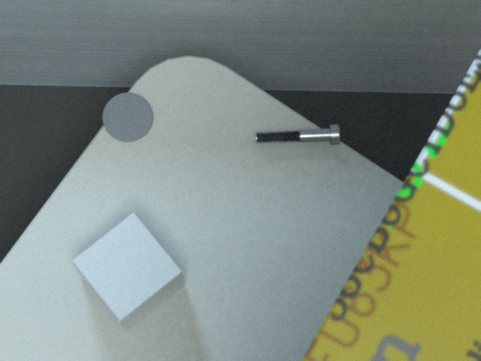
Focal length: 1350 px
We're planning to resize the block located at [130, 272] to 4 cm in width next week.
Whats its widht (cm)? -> 3 cm
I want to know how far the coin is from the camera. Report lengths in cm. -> 62 cm
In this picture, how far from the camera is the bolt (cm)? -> 62 cm
